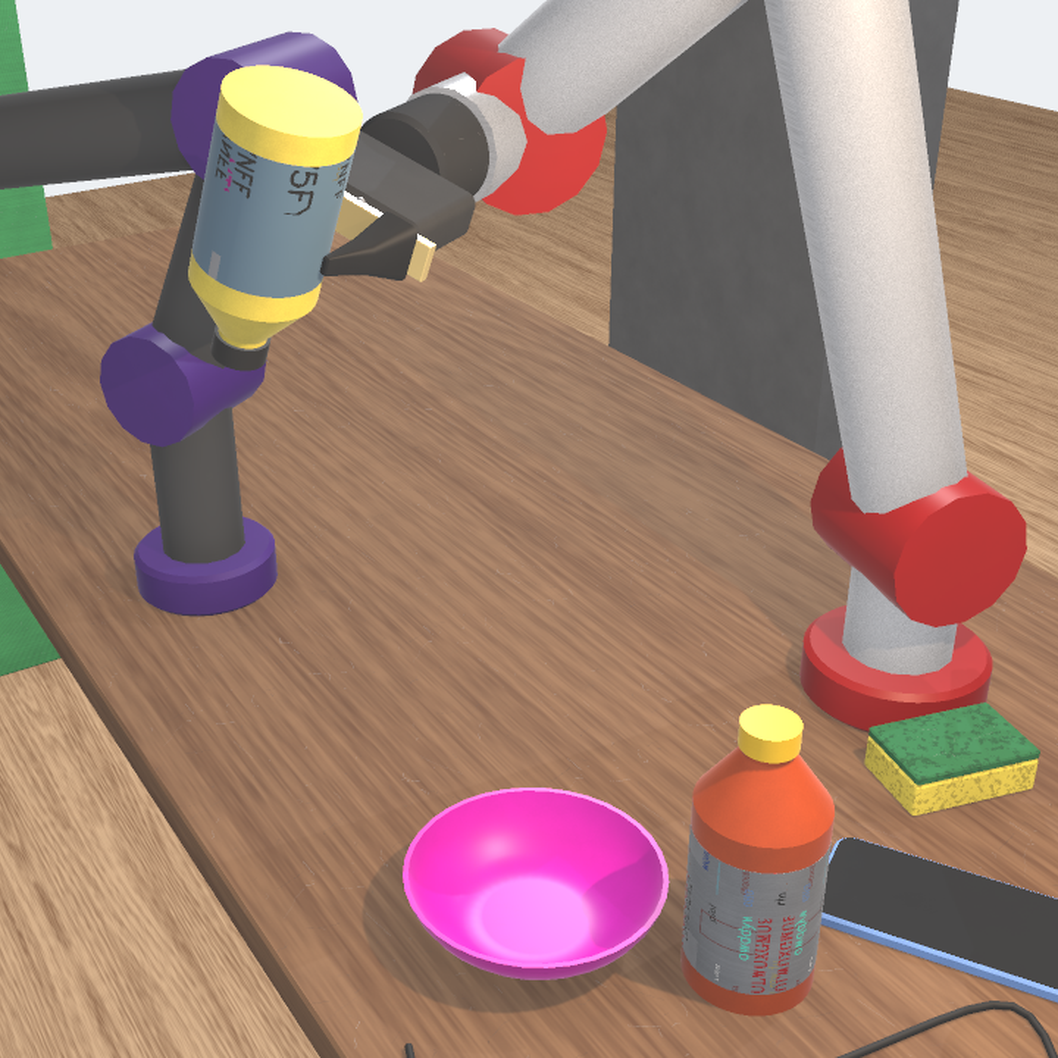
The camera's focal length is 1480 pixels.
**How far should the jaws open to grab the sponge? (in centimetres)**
6.2 cm

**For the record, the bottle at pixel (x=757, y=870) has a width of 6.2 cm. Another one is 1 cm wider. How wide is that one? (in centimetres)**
7.2 cm

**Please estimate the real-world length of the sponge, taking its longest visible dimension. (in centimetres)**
8.7 cm

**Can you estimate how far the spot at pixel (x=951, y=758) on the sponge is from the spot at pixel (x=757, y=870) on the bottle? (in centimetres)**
21.9 cm

